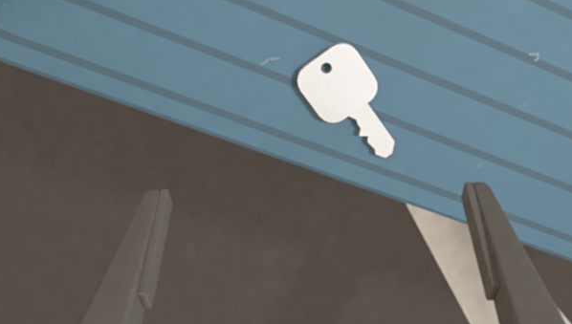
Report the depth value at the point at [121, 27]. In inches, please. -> 7.7
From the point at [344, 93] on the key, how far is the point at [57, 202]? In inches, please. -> 44.4
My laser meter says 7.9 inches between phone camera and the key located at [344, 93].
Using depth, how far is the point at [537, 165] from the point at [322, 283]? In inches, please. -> 44.2
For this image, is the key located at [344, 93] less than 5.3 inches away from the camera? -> No.
